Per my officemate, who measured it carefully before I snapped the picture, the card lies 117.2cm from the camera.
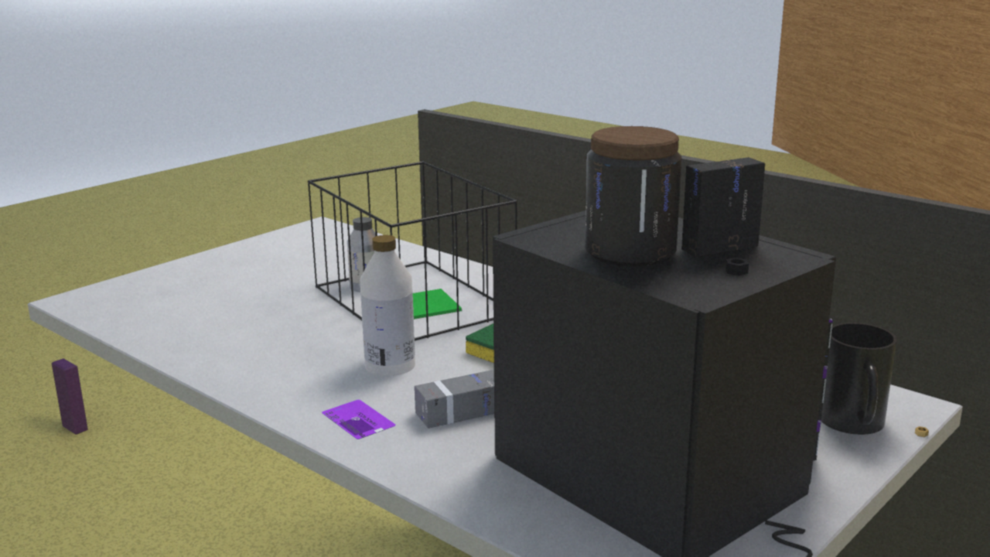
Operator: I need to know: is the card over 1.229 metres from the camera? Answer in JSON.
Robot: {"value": false}
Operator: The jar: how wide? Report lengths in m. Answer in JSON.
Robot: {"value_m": 0.081}
